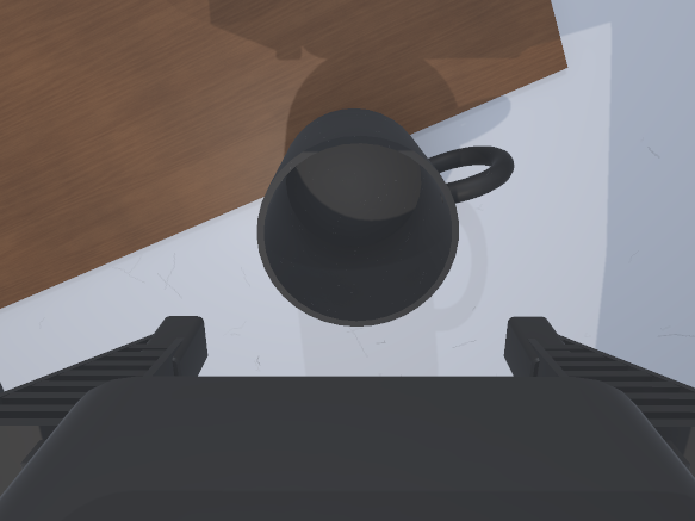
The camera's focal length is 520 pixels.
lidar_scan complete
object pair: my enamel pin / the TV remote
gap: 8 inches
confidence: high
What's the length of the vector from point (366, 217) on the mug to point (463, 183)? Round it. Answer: 4 inches
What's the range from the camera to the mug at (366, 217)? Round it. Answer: 12 inches
